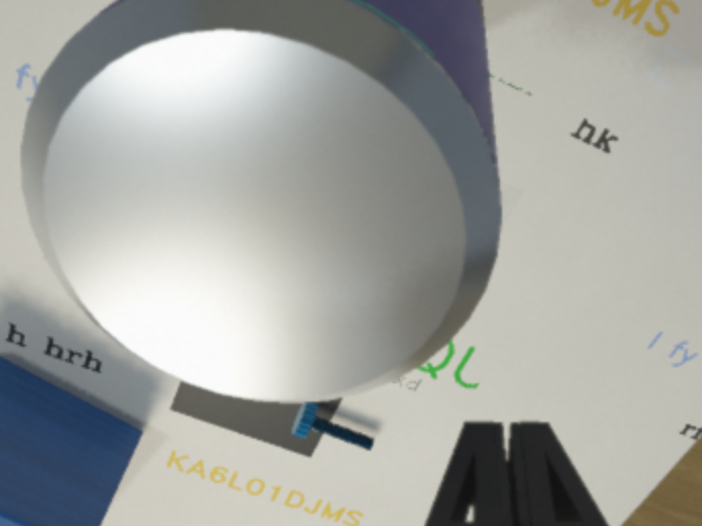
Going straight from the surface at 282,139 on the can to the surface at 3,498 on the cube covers 20.4cm.
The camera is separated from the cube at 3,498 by 24.8cm.
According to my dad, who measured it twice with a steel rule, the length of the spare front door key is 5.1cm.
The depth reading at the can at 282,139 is 8.4cm.
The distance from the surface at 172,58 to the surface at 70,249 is 2.6cm.
